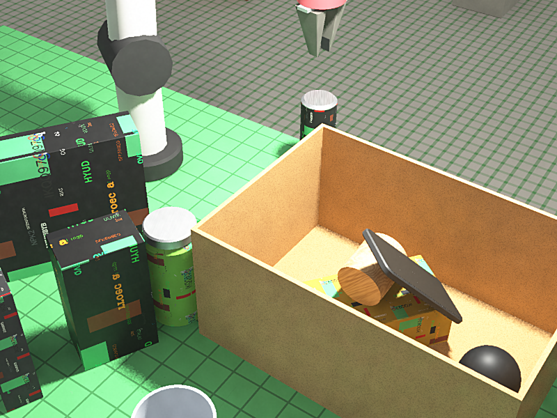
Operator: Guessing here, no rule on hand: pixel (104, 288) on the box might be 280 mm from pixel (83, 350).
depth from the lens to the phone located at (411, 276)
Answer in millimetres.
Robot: Roughly 828 mm
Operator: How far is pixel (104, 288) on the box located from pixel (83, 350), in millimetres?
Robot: Roughly 90 mm
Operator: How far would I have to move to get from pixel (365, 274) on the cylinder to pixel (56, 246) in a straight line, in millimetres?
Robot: Roughly 338 mm
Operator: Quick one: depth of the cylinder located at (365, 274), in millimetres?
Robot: Roughly 854 mm
